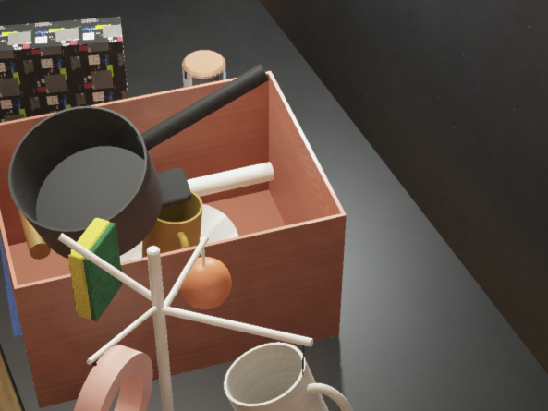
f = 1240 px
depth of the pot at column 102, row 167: 1.58m
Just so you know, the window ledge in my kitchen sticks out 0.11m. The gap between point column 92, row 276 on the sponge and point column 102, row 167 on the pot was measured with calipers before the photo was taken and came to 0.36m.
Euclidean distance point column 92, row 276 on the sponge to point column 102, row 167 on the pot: 0.36m
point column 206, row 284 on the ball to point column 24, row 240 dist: 0.53m
